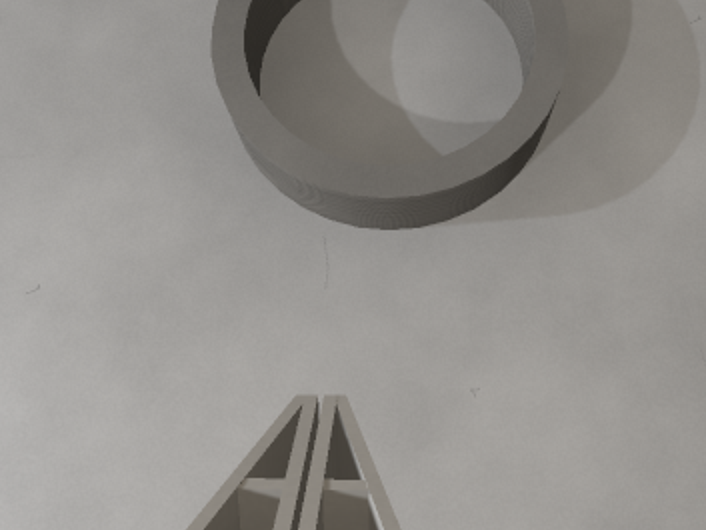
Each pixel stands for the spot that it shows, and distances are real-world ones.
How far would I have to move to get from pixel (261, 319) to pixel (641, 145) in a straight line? Estimated: 11.5 centimetres.
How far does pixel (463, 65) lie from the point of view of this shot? The camera is 22.9 centimetres from pixel (463, 65).
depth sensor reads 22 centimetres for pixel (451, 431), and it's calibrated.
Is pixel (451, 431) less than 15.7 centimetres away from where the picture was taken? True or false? false
